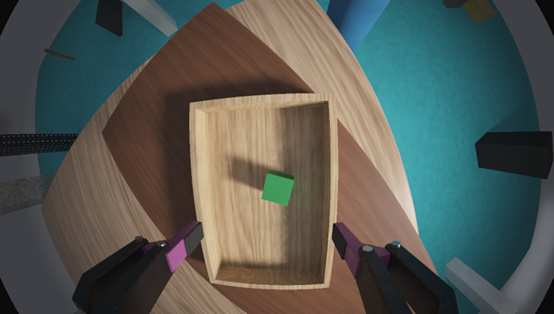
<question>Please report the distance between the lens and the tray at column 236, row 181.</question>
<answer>That's 0.206 m.</answer>
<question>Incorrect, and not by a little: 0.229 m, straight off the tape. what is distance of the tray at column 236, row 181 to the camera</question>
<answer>That's given as 0.229 m.</answer>
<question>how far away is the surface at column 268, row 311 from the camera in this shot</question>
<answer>The depth is 0.246 m.</answer>
